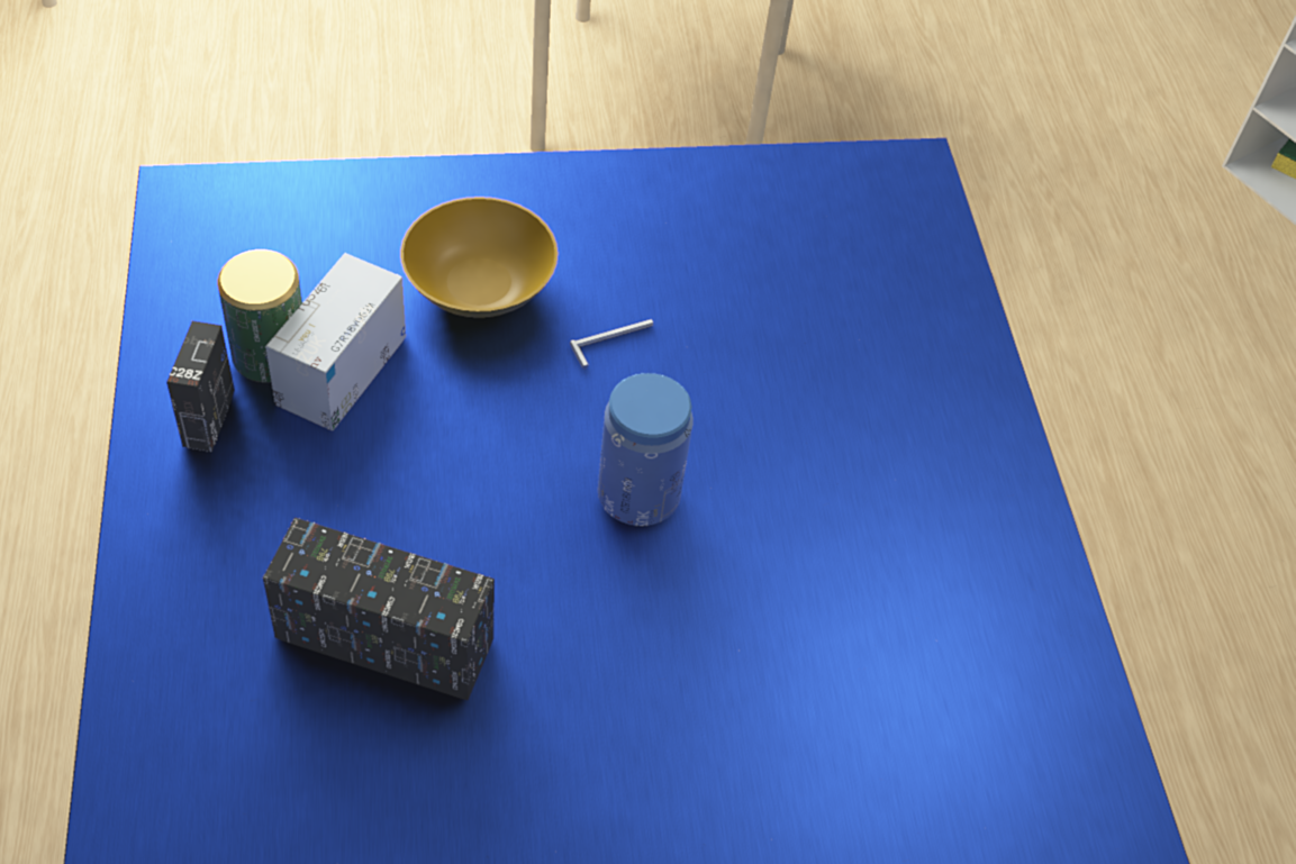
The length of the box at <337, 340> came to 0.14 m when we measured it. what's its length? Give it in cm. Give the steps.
Physical size ≈ 14.0 cm (your figure)
Answer: 14.0 cm
